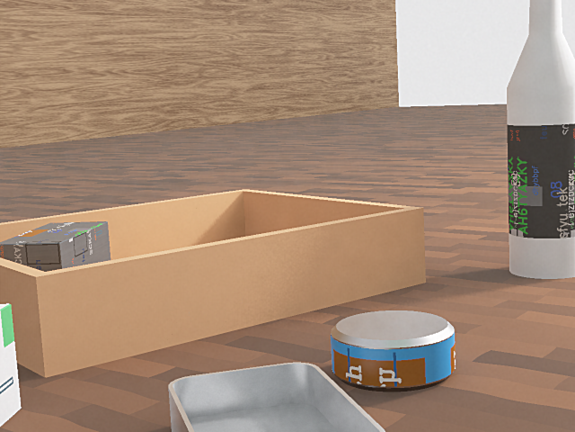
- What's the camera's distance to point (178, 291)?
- about 29.1 inches
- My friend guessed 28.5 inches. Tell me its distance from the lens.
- about 29.1 inches
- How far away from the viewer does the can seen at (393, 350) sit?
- about 23.5 inches
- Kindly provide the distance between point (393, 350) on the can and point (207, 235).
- about 20.8 inches
